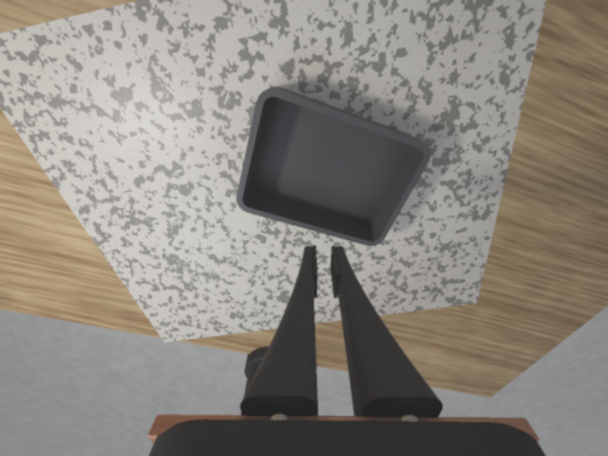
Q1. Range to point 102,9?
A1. It's roughly 200 millimeters from the lens.

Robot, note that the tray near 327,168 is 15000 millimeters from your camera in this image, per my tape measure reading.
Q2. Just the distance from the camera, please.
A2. That 15000 millimeters doesn't fit this picture. I'd estimate 263 millimeters.

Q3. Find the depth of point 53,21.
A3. Depth: 204 millimeters.

